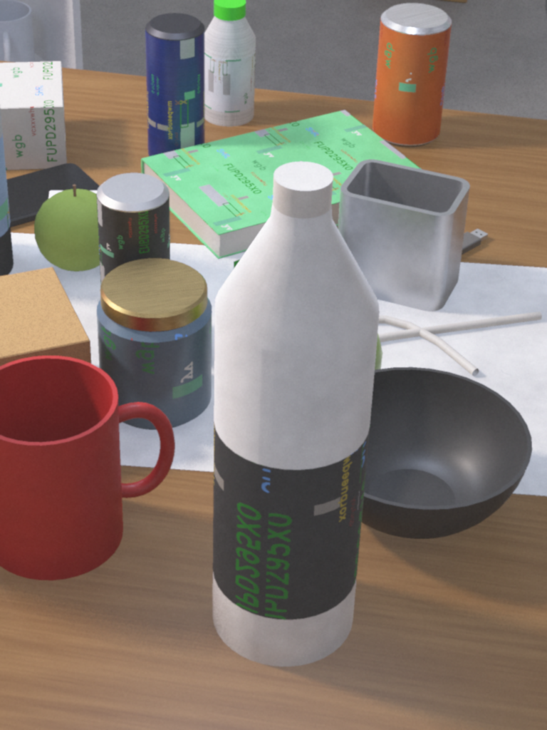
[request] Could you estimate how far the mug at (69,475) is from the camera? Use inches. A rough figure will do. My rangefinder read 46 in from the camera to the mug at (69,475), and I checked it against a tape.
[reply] 46 in
